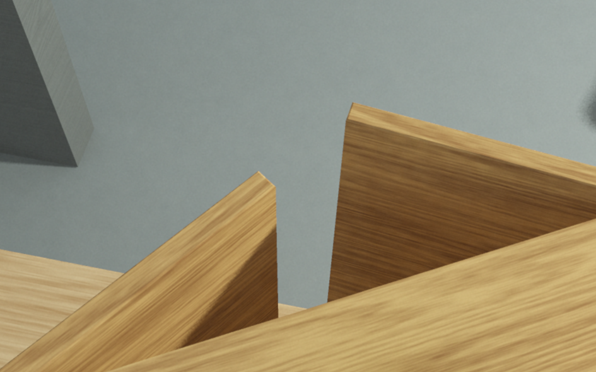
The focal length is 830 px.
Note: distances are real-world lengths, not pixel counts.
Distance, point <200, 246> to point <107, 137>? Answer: 1489 millimeters
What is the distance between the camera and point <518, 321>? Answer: 404 millimeters
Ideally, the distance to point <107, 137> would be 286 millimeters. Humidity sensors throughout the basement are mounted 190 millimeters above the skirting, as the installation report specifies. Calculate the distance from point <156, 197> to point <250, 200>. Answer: 1369 millimeters
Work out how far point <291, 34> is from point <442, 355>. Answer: 1697 millimeters
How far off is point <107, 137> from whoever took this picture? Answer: 1860 millimeters
